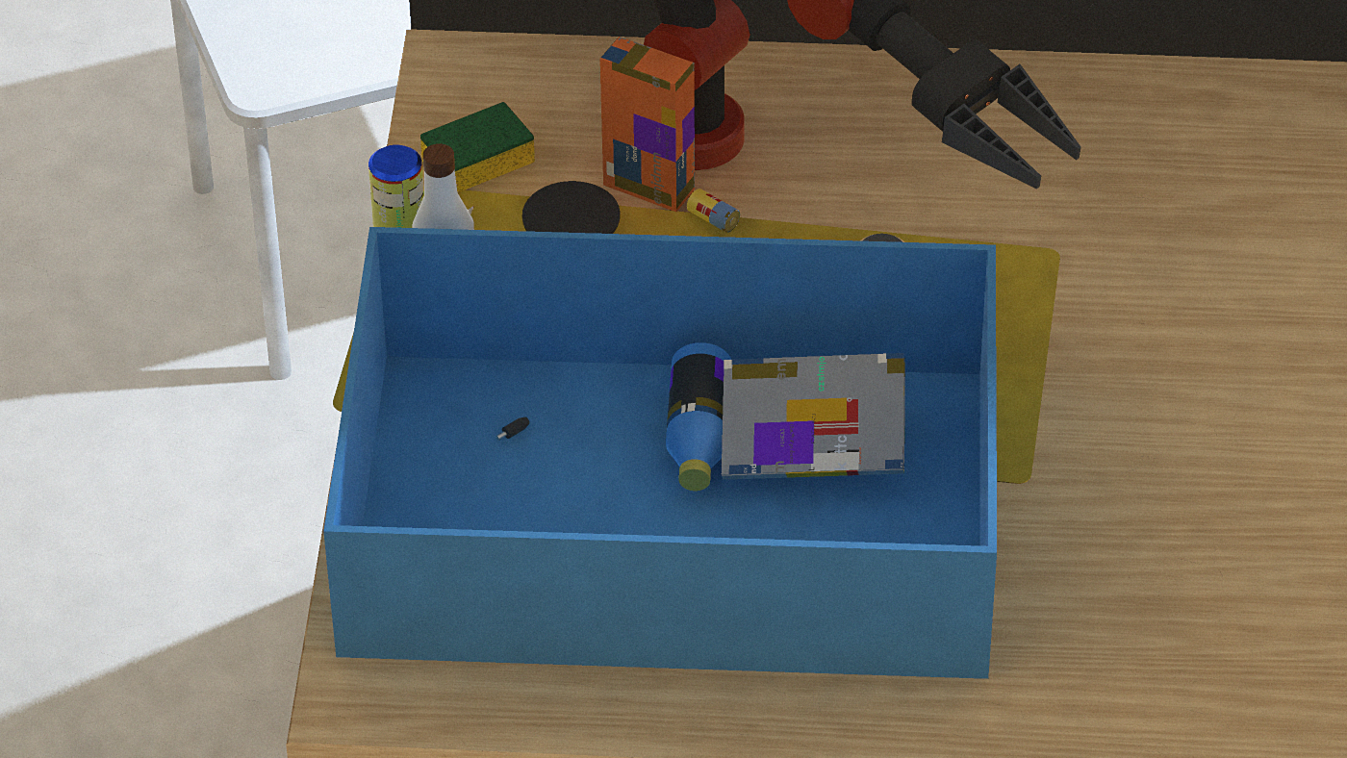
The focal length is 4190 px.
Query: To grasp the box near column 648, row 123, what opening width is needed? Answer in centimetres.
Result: 10 centimetres
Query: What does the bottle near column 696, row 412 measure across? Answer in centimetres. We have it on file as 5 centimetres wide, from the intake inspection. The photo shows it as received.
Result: 5 centimetres
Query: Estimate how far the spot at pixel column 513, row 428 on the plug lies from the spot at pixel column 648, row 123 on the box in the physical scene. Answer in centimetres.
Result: 35 centimetres
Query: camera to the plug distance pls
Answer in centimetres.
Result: 381 centimetres
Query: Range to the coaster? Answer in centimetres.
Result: 403 centimetres
